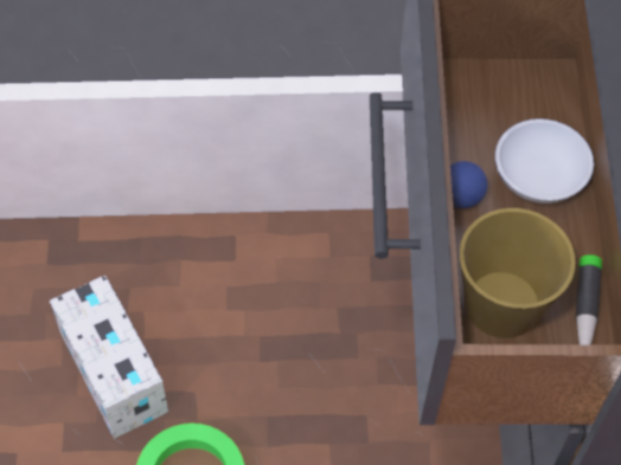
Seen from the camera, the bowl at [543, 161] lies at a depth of 112 cm.
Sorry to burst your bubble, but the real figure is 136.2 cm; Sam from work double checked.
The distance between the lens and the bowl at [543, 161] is 136.2 cm.
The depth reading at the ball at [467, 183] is 129.8 cm.
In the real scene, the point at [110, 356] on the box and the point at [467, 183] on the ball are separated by 53.8 cm, point to point.
